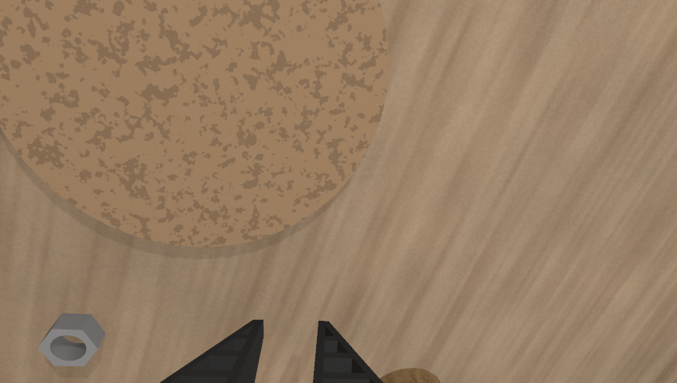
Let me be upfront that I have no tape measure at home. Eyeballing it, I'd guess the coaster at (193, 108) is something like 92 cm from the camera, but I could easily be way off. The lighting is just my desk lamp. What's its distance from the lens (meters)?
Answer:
0.1
